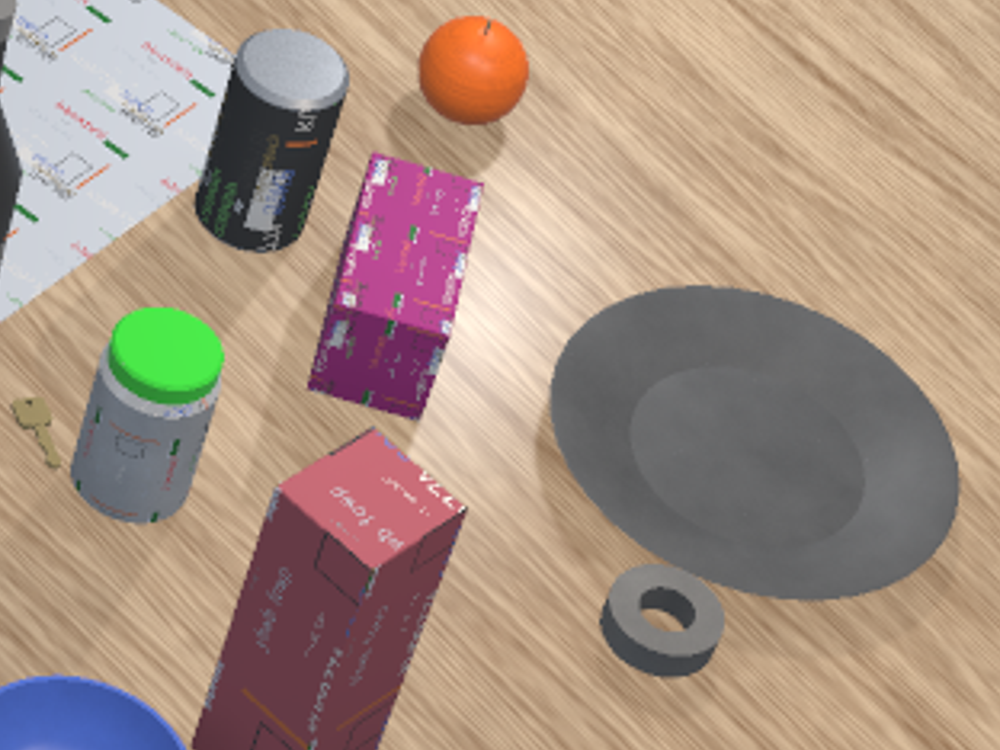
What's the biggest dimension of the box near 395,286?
about 0.15 m

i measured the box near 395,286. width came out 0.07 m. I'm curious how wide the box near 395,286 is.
0.07 m

